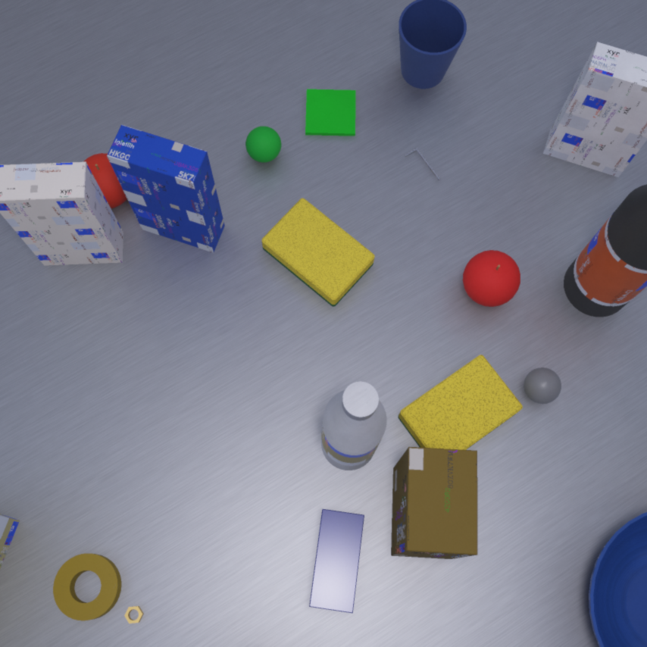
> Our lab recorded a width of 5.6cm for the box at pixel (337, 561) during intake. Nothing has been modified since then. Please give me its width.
5.6cm
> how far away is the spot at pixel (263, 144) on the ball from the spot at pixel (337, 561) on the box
approximately 61.7cm
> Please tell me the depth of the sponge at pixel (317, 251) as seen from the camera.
approximately 123.8cm
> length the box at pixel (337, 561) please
approximately 12.5cm
